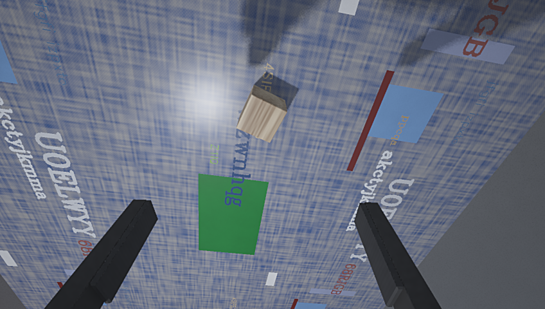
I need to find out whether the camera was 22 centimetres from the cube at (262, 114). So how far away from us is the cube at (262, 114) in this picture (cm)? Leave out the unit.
17.5
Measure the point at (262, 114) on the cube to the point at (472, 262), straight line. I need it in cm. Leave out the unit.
225.6
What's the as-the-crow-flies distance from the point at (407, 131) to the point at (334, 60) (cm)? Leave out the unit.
10.3
